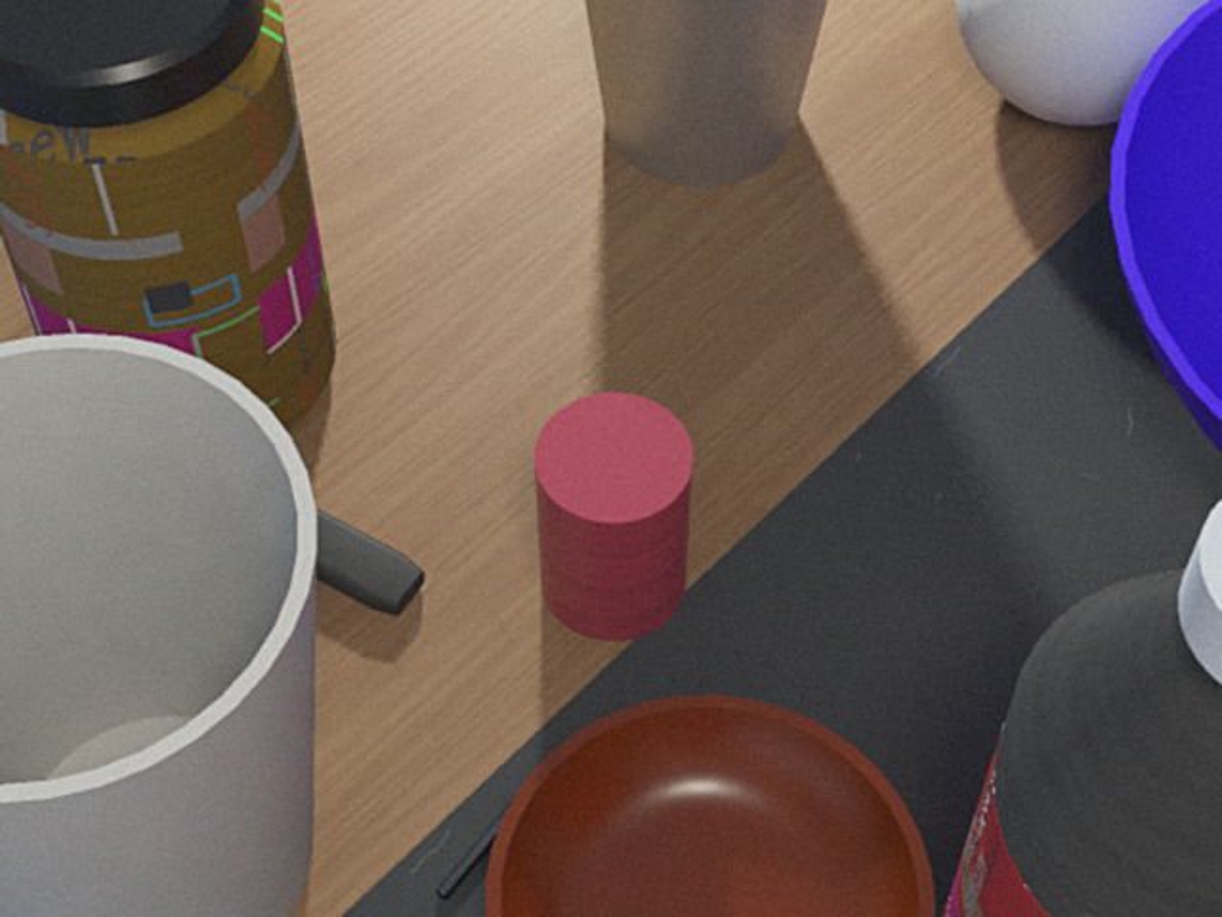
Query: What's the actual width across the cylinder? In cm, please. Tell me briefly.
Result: 3.1 cm
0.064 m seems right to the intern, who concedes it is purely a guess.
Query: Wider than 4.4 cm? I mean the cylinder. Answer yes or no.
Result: No.
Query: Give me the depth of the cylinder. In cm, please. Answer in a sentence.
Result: It's 43.7 cm away.
